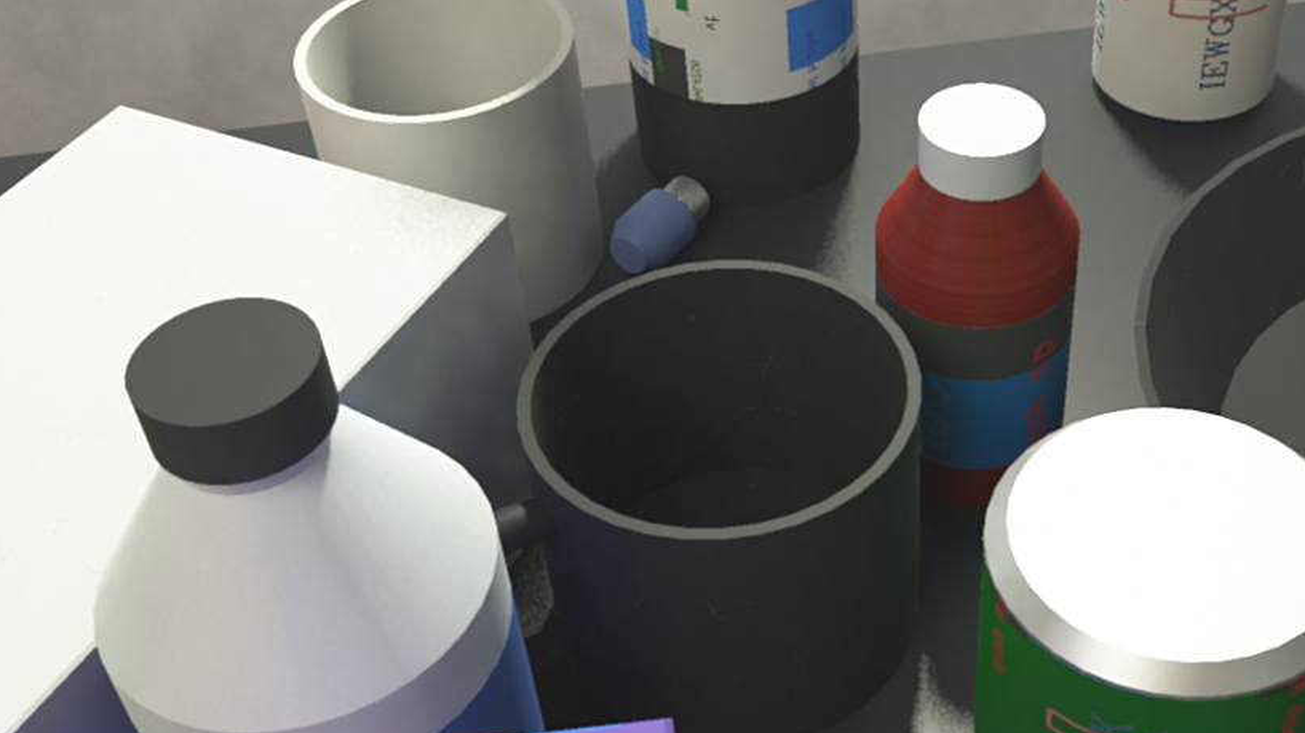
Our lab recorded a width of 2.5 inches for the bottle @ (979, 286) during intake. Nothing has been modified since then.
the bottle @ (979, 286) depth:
21.1 inches.
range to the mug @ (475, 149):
24.4 inches.
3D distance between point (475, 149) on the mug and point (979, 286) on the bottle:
7.9 inches.
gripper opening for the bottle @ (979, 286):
2.5 inches.
